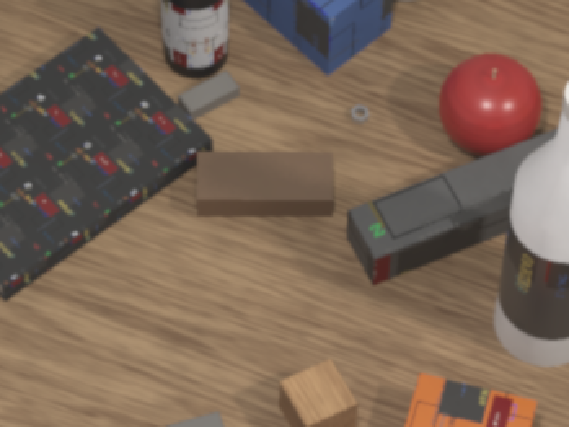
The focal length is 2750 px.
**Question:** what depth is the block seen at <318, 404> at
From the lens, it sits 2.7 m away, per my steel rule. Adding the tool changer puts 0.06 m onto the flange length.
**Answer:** The camera is separated from the block seen at <318, 404> by 2.7 m.

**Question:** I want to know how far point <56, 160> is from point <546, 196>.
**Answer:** Straight-line distance, point <56, 160> to point <546, 196>: 0.58 m.

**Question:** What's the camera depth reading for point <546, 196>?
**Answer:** Point <546, 196> sits 2.56 m from the camera.

